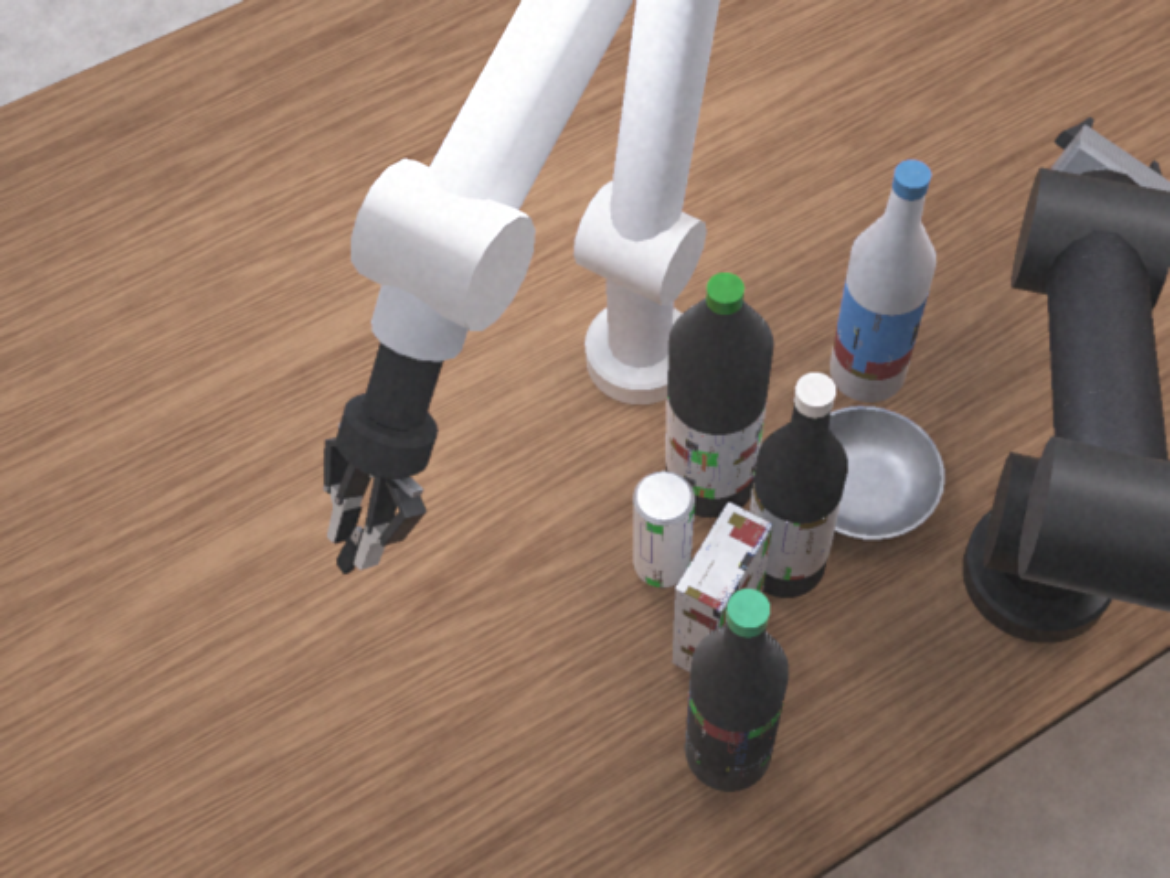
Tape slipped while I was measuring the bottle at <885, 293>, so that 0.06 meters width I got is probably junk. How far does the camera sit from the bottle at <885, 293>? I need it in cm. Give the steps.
Physical size ≈ 7.3 cm
Edges: (848, 270), (928, 290)
Size in pixels = √((928 − 848)² + (290 − 270)²) = 82 px
Focal length ≈ 1560 px
Distance from the camera = focal length × physical size ÷ size in pixels = 1560 × 7.3 ÷ 82 = 138.9 cm
